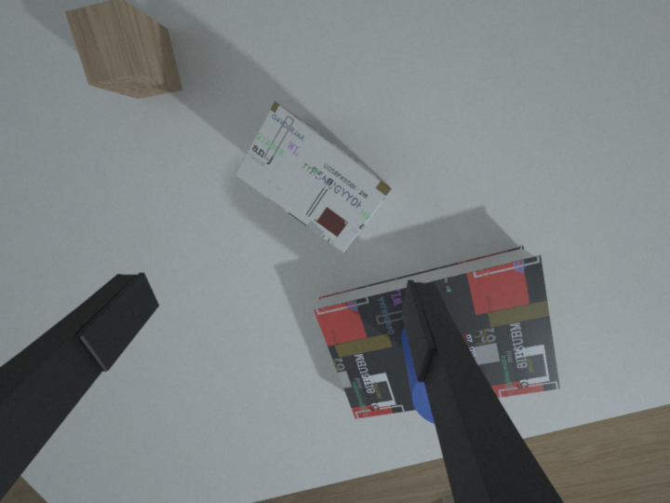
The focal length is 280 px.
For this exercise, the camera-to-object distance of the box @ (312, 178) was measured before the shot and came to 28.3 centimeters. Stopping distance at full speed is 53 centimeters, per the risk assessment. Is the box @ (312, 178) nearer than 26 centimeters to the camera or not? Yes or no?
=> No.
